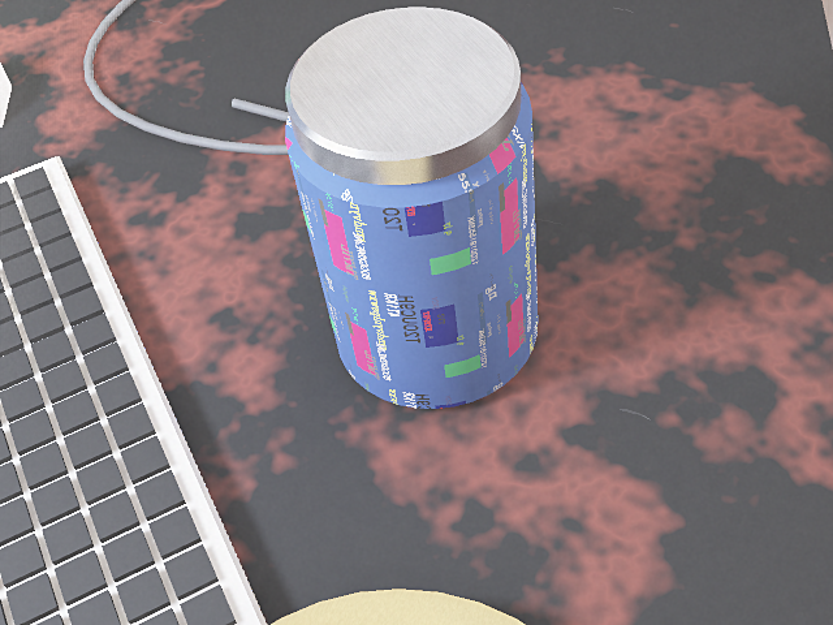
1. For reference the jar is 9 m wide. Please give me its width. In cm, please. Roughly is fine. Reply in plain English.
It looks closer to 9 centimeters, so I'd double-check that 9 m.
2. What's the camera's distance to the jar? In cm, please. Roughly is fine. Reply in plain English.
Around 37 centimeters.
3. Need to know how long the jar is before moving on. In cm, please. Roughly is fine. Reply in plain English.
16 centimeters end to end.
